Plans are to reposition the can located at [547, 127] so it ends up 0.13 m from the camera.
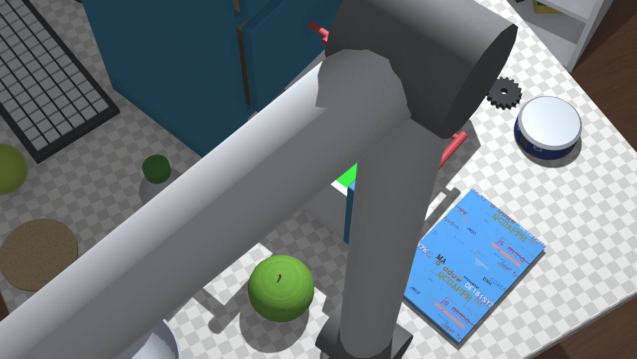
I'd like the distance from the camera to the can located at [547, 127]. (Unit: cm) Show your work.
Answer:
Real size ≈ 8.4 cm
Endpoints: (518, 113), (576, 142)
Size in the image = sqrt((576 - 518)^2 + (142 - 113)^2) = 65 px
Focal length ≈ 850 px
Depth = focal length * real size / size in the image = 850 * 8.4 / 65 = 109.8 cm
